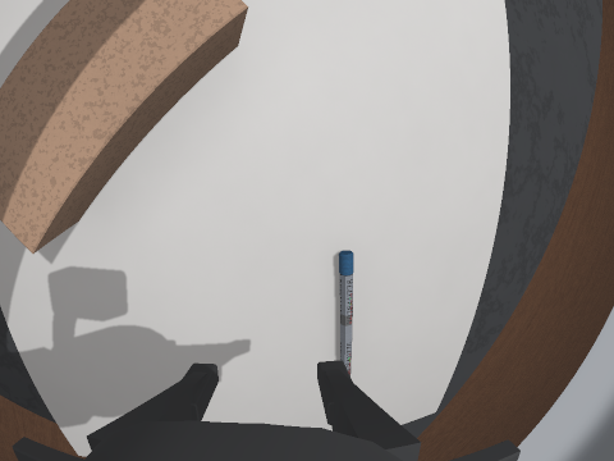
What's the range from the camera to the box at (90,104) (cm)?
approximately 8.3 centimetres
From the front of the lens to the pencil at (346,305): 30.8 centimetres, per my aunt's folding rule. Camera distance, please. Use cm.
30.8 centimetres
